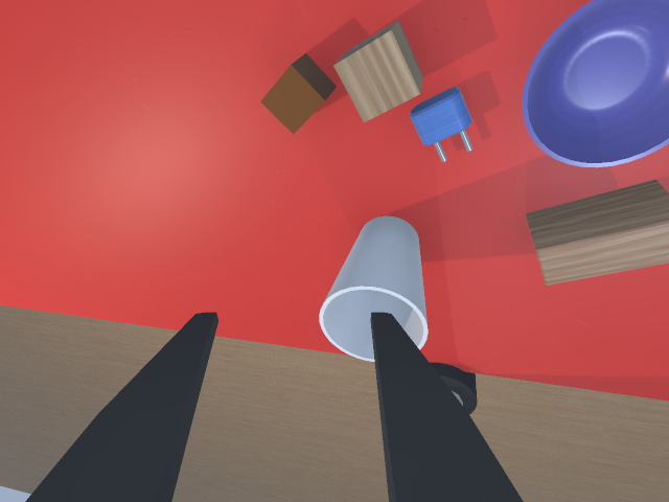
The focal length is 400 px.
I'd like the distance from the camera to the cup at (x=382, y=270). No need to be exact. 0.28 m
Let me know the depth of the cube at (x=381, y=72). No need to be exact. 0.24 m
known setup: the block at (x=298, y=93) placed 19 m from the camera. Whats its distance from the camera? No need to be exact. I think there's been a mix-up: it looks like 0.27 m, not 19 m.
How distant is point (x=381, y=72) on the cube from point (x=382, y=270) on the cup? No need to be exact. 0.13 m
